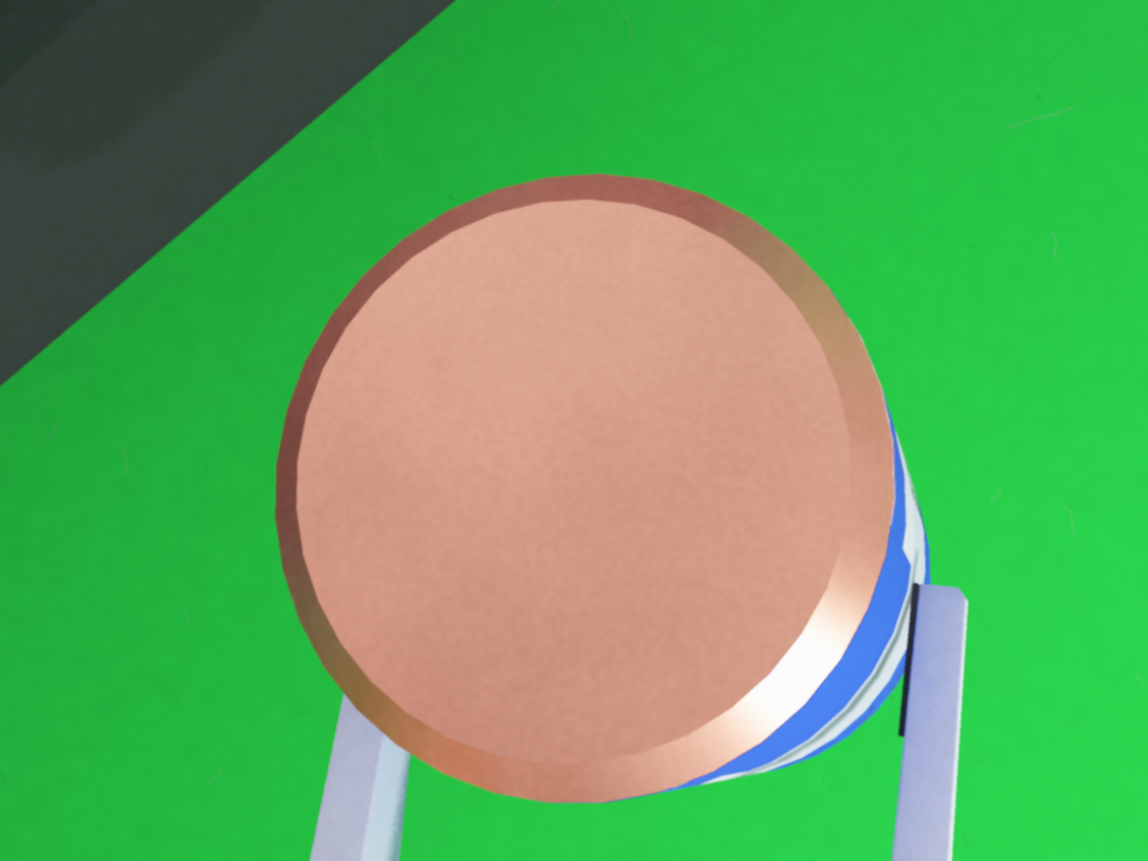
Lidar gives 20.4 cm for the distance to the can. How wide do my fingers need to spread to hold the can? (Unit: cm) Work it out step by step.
Distance from the camera = 20.4 cm, as given
Endpoints: (280, 550), (893, 426)
Size in pixels = sqrt((893 - 280)^2 + (550 - 426)^2) = 625 px
Focal length: about 1800 px
Physical size = distance from the camera * size in pixels / focal length = 20.4 * 625 / 1800 = 7.1 cm
